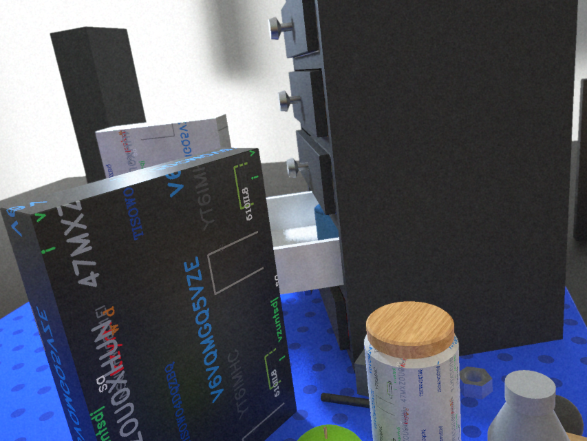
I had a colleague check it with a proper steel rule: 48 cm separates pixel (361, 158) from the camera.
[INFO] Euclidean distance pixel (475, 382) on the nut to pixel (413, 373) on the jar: 17.1 cm
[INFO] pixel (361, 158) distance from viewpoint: 48 cm
